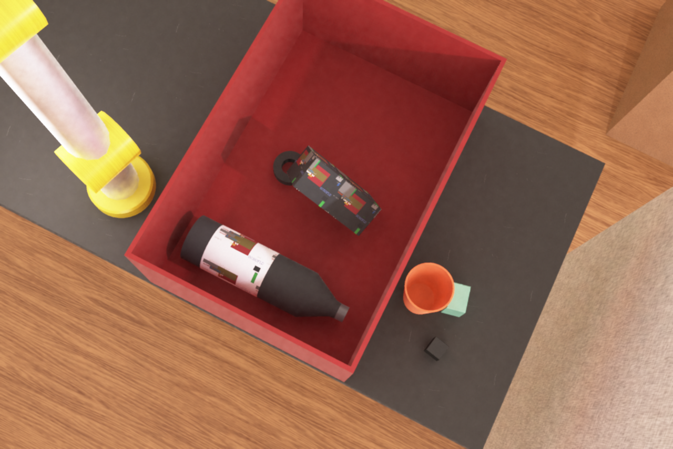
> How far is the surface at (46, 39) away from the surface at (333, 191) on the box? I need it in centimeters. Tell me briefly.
Approximately 68.2 centimeters.
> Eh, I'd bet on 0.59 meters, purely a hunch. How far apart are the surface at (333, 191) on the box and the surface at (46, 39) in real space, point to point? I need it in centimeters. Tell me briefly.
It comes to 68.2 centimeters.
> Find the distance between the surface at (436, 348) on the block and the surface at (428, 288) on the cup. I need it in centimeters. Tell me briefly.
My estimate is 11.7 centimeters.
